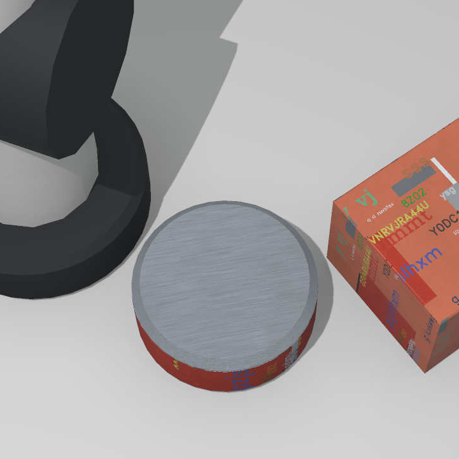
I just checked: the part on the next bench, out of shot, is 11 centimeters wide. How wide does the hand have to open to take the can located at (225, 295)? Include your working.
Distance from the camera ≈ 59.5 cm
Endpoints: (132, 296), (317, 296)
Apparent span = 317 − 132 = 185 px
Focal length ≈ 1320 px
True span = distance from the camera × apparent span / focal length = 59.5 × 185 / 1320 = 8.3 cm
